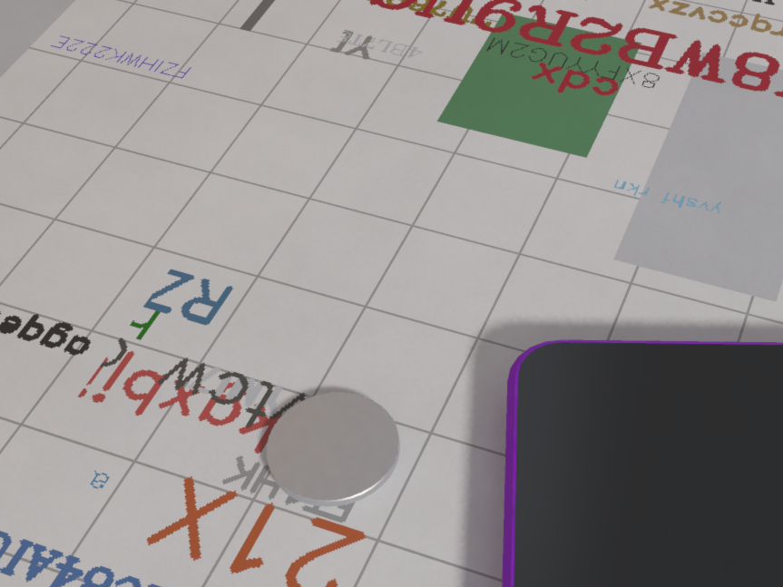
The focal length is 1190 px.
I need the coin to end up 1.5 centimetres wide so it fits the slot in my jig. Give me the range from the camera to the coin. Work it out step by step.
Actual size ~ 2.4 cm
Opposite edges: (268, 462), (398, 436)
Apparent size = sqrt((398 - 268)**2 + (462 - 436)**2) = 133 px
Depth = focal length * actual size / apparent size = 1190 * 2.4 / 133 = 21.5 cm
